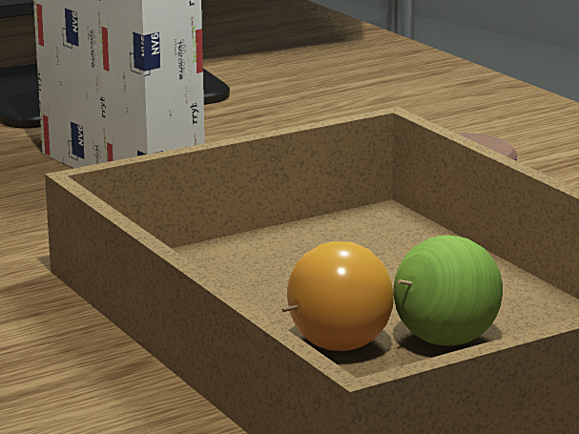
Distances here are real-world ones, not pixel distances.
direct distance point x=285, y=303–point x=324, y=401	26.3 cm
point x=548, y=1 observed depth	461.8 cm
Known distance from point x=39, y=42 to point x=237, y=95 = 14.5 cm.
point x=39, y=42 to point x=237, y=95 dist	14.5 cm
